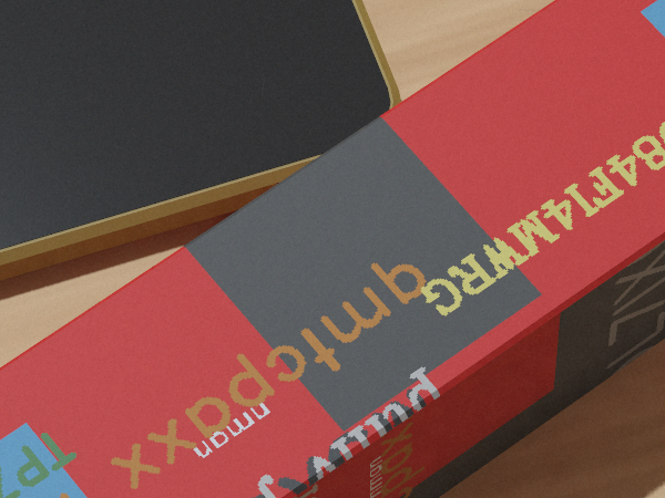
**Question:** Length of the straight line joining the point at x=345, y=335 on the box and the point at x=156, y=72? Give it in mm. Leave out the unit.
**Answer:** 79

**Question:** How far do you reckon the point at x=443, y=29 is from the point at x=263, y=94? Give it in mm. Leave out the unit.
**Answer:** 37

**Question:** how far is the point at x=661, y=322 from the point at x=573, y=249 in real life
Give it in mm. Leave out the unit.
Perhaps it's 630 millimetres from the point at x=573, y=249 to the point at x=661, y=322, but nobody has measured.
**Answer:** 34

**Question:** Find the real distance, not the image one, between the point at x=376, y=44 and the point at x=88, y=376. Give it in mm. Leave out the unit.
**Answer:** 96

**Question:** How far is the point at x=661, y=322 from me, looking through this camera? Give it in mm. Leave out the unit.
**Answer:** 621

